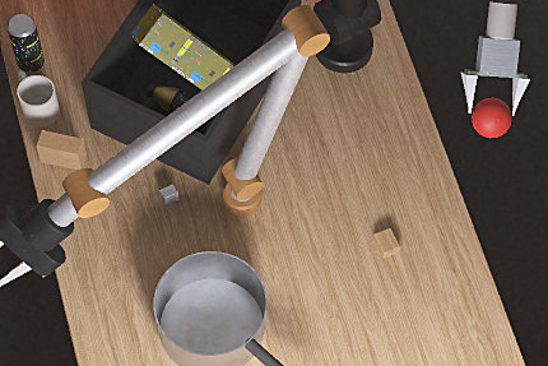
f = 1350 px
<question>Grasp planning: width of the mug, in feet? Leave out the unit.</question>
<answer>0.2</answer>
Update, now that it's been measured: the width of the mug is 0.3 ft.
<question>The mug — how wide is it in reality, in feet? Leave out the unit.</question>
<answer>0.3</answer>
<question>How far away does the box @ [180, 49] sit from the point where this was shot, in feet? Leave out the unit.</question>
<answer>10.5</answer>
